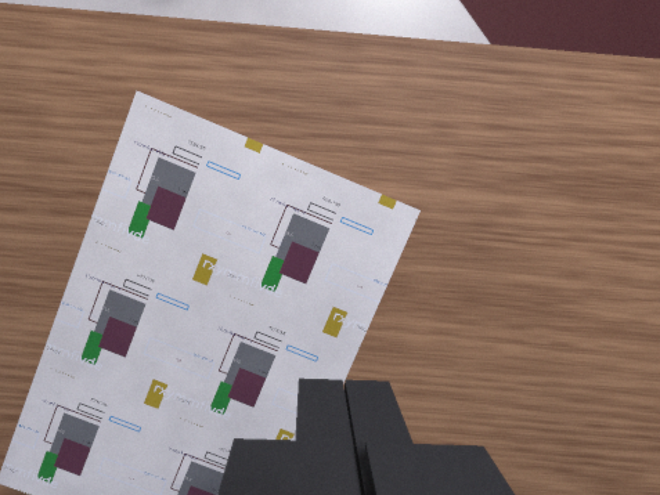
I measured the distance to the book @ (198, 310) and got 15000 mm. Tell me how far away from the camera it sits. That 15000 mm doesn't fit this picture. I'd estimate 230 mm.
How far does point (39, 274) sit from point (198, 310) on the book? 97 mm
